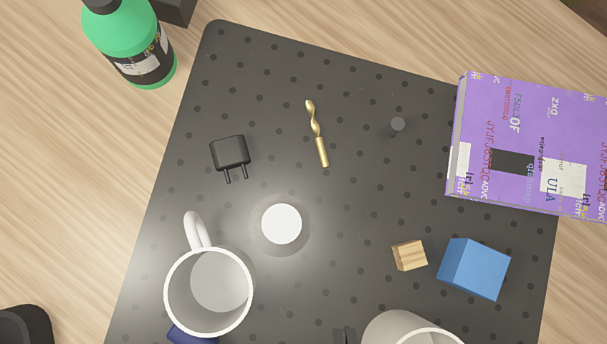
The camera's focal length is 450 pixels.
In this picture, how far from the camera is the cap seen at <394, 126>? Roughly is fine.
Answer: 19 in.
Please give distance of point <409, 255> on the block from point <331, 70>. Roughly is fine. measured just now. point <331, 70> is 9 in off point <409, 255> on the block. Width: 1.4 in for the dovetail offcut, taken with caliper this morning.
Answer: 9 in.
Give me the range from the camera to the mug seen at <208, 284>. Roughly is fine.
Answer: 19 in.
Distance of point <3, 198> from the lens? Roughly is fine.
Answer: 19 in.
